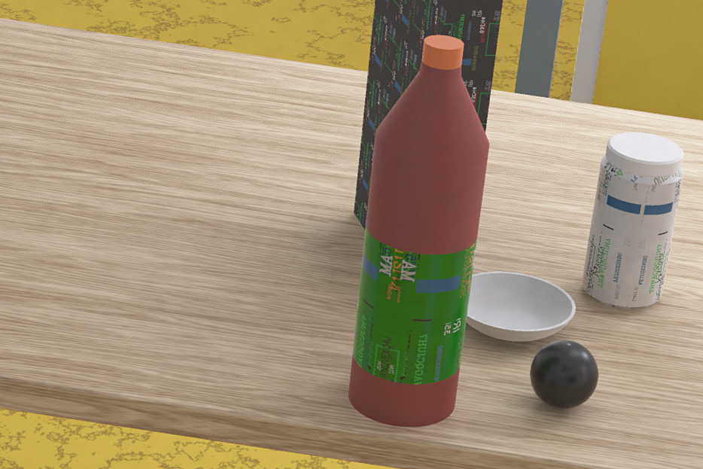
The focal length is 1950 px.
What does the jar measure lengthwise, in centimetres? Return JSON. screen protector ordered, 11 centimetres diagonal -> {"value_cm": 16}
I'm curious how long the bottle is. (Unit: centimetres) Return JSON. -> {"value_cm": 32}
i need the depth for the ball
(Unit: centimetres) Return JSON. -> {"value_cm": 158}
